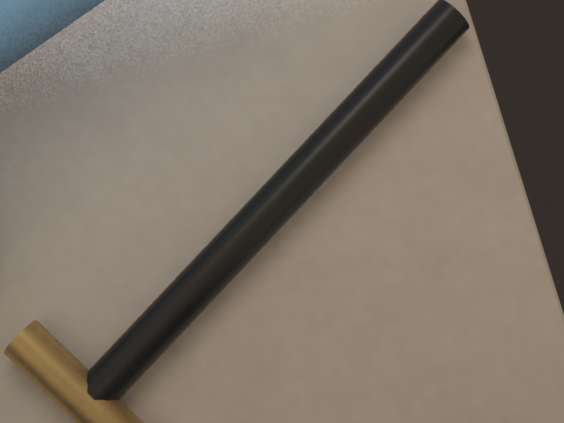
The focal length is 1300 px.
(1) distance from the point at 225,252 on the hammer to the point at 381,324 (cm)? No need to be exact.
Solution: ~10 centimetres
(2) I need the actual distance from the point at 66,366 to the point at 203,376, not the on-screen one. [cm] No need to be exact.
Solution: ~8 centimetres
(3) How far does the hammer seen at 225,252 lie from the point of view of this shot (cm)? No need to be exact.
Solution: ~75 centimetres
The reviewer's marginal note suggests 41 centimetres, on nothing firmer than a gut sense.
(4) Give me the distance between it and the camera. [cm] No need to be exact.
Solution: ~75 centimetres
